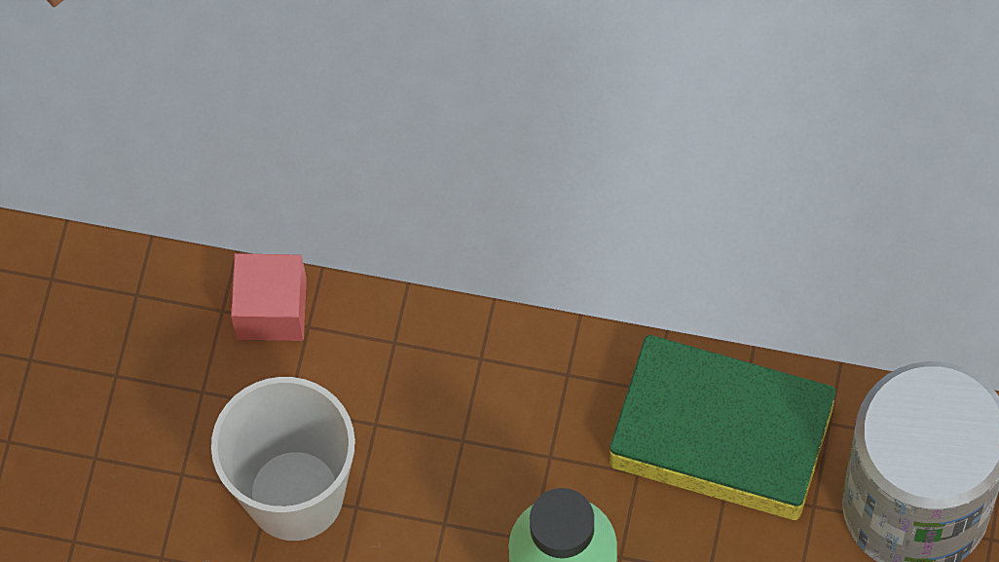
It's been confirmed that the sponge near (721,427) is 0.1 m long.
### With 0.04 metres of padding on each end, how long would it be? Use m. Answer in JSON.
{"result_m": 0.18}

